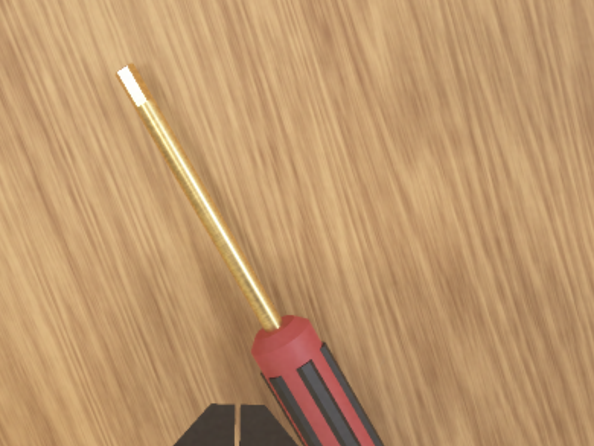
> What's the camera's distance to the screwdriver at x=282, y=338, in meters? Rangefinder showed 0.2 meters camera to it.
0.2 meters
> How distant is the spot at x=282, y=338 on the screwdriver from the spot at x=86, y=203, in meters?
0.065 meters
